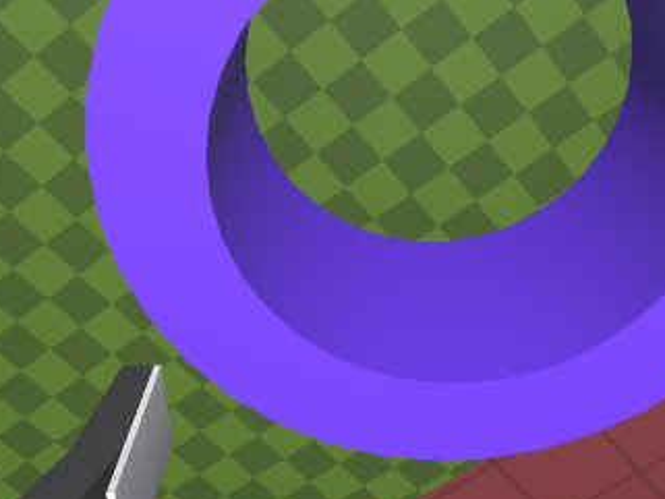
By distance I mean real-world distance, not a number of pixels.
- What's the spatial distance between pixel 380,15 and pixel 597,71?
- 4.5 centimeters
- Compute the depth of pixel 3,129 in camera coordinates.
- 16.8 centimeters
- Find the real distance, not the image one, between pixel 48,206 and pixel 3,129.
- 1.8 centimeters
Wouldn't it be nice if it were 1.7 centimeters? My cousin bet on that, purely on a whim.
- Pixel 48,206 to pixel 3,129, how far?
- 1.8 centimeters
